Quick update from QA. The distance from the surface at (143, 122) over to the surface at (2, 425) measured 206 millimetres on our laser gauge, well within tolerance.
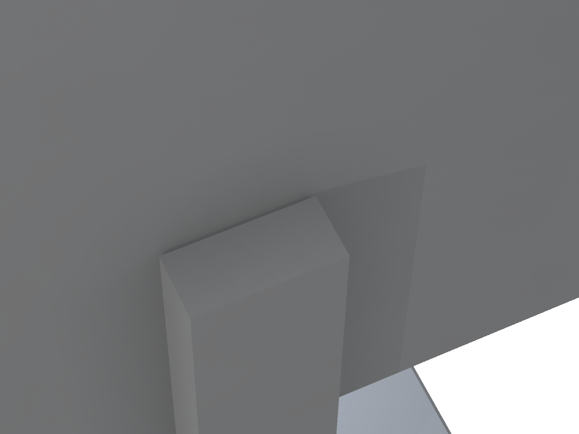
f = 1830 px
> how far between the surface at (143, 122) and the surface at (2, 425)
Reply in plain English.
It's 206 millimetres, as stated.
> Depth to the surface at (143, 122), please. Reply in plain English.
The depth is 687 millimetres.
